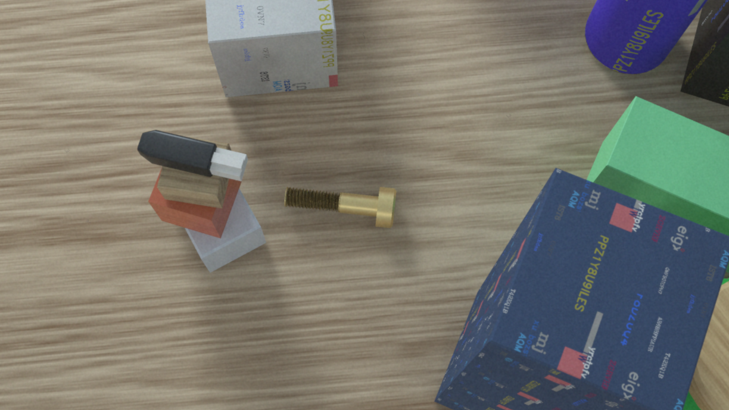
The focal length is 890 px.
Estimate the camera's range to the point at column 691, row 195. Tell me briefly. Its depth is about 45.5 cm.
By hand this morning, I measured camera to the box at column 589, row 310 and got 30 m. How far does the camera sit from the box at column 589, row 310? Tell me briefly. I think there's been a mix-up: it looks like 29.5 cm, not 30 m.
